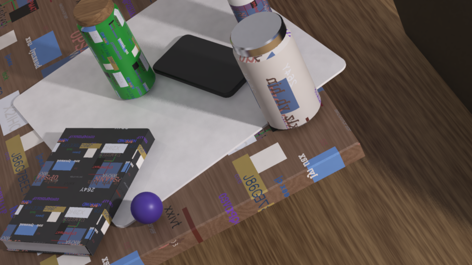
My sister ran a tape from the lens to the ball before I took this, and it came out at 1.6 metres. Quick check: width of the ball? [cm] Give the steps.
Depth ≈ 160.0 cm (given)
Edges: (130, 207), (162, 207)
Size in the image = 162 - 130 = 32 px
Focal length ≈ 1280 px
Real size = depth × size in the image / focal length = 160.0 × 32 / 1280 = 4.0 cm
